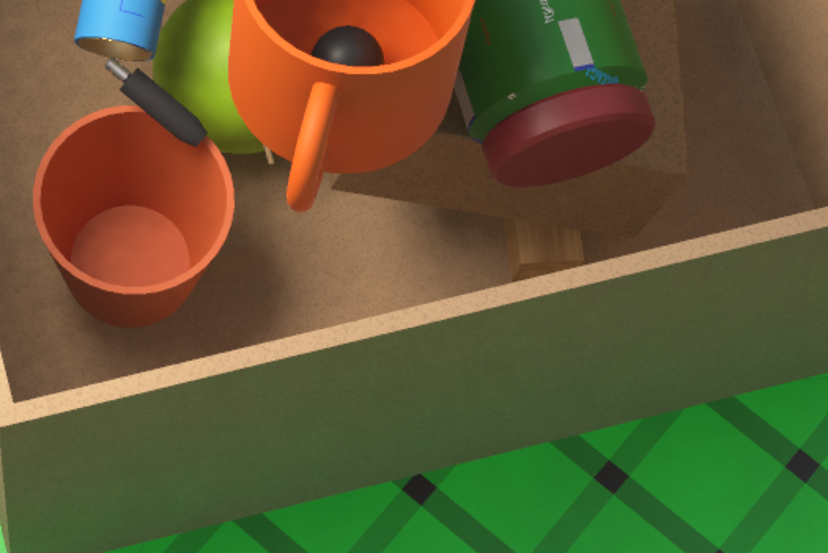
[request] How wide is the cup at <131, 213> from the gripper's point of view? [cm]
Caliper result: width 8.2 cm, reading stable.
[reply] 8.2 cm
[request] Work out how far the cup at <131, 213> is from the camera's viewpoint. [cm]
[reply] 119.5 cm
